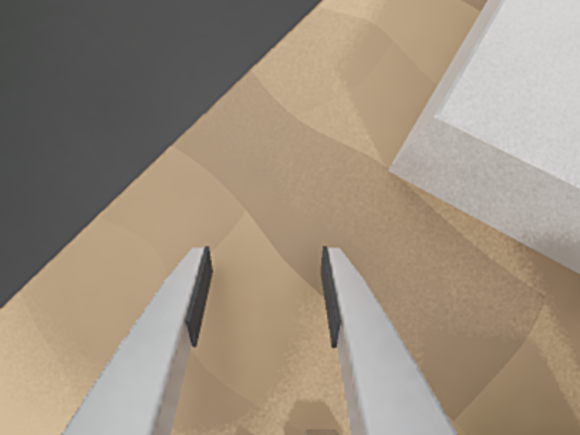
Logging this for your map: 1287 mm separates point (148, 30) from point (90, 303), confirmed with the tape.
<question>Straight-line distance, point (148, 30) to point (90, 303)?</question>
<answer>1287 mm</answer>
